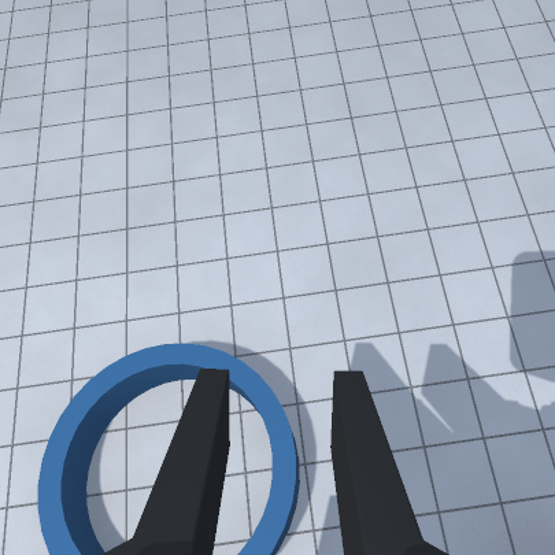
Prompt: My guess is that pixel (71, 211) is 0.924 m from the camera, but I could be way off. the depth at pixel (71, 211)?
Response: 0.291 m

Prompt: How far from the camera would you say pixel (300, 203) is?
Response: 0.282 m

